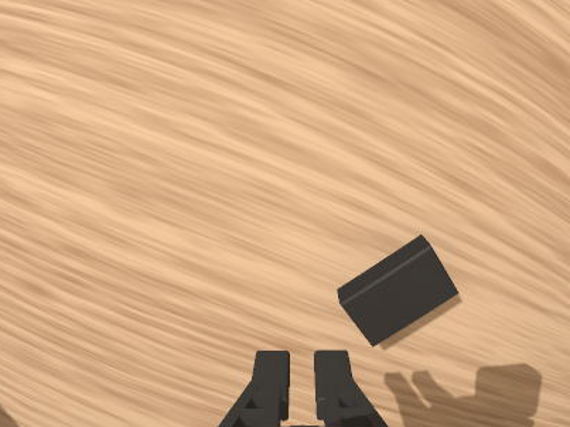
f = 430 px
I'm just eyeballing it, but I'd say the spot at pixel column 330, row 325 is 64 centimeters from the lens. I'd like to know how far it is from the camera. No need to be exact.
24 centimeters
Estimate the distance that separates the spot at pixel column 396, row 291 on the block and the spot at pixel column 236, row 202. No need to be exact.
10 centimeters
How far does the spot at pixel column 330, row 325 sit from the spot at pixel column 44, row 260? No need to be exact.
18 centimeters
